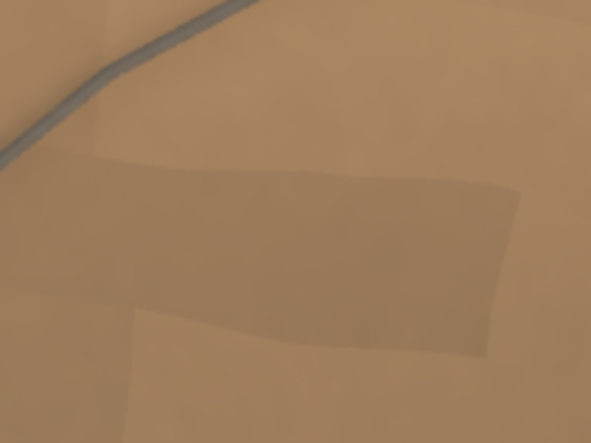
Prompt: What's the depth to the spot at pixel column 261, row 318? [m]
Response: 0.21 m.

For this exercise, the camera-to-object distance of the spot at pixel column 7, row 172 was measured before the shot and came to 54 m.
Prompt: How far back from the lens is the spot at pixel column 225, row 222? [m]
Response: 0.203 m.

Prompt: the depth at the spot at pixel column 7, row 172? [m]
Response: It looks closer to 0.195 m, so I'd double-check that 54 m.

